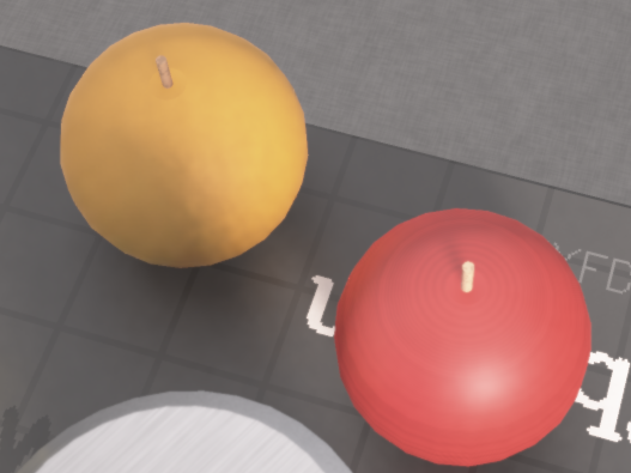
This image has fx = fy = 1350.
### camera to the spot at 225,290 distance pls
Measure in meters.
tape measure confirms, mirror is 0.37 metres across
around 0.363 meters

